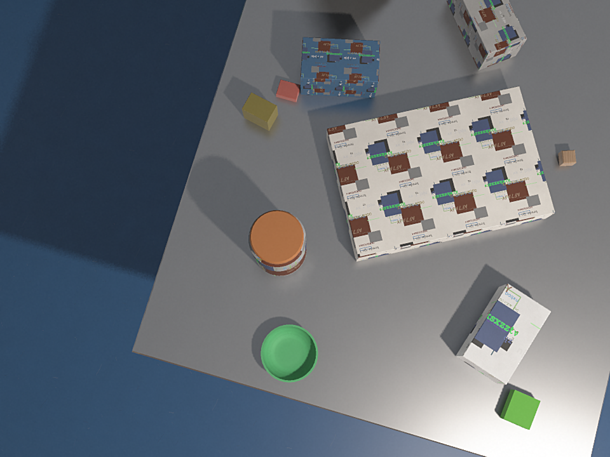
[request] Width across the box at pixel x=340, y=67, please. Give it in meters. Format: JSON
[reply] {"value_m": 0.12}
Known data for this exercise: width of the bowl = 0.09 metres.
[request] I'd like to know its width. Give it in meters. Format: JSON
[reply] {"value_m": 0.09}
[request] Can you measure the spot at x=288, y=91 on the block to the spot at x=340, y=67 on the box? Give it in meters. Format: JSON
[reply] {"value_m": 0.11}
